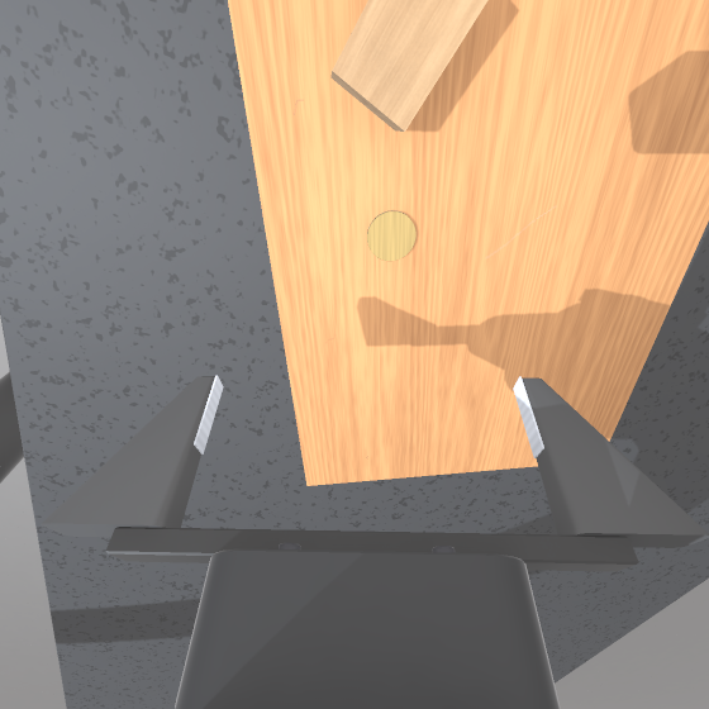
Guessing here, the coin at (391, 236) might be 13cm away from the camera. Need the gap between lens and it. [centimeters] It's roughly 17.4cm from the lens.
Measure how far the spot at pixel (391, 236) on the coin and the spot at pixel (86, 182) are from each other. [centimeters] Roughly 13.2cm in a straight line.
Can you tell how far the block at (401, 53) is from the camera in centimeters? About 12.3cm.
